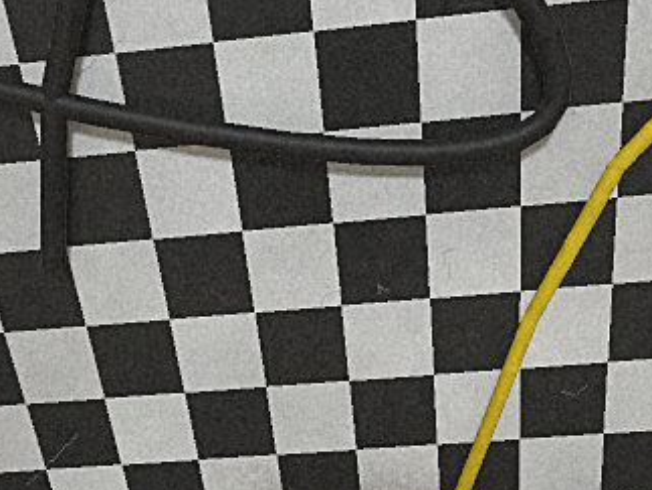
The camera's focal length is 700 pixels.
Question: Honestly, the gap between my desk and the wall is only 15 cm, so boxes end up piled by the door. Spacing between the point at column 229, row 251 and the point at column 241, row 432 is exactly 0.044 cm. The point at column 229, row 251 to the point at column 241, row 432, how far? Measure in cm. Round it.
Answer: I think there's been a mix-up: it looks like 5 cm, not 0.044 cm.

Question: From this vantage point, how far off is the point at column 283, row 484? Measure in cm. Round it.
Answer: approx. 17 cm

